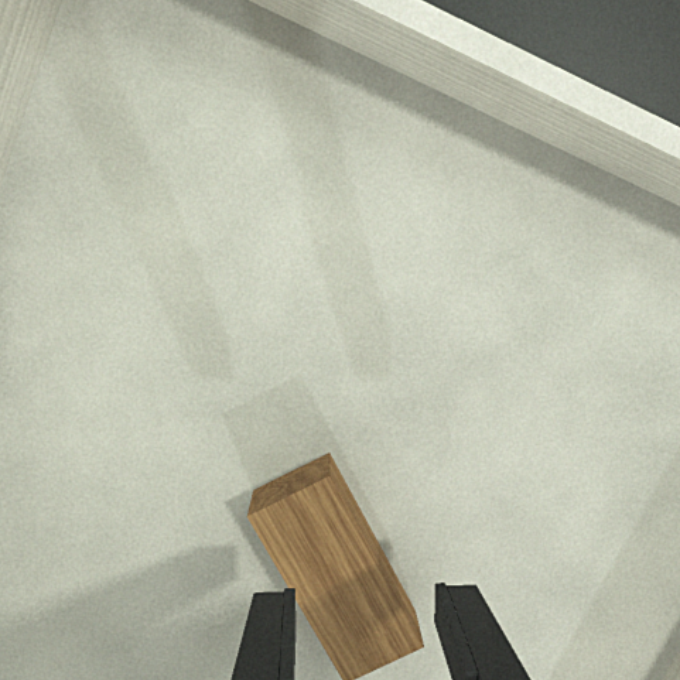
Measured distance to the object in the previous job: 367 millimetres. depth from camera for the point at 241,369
about 164 millimetres
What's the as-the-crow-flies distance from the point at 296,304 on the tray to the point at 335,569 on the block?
about 62 millimetres
